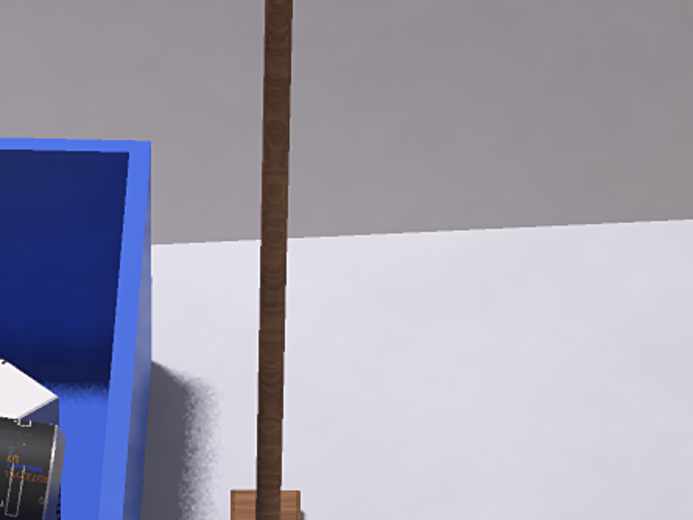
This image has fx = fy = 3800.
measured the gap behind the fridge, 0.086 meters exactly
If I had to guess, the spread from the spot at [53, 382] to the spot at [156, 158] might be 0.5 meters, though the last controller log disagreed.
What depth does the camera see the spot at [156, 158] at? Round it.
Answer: 3.2 meters
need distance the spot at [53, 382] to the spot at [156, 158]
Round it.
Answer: 1.5 meters
